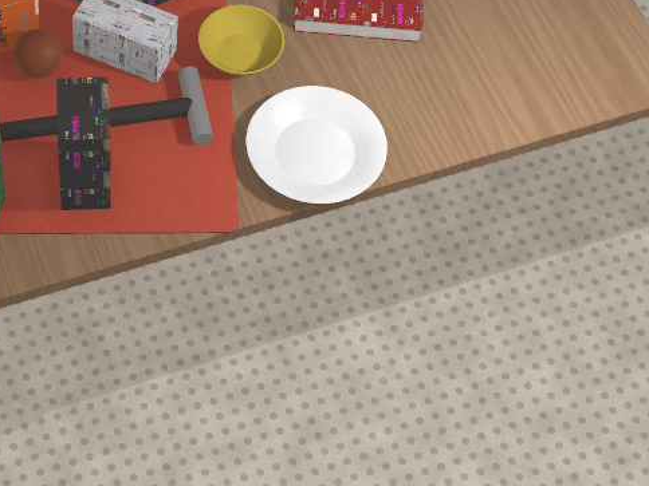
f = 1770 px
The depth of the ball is 2.4 m.
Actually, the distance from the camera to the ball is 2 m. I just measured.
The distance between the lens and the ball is 2 m.
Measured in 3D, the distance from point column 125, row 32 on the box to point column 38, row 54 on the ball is 0.1 m.
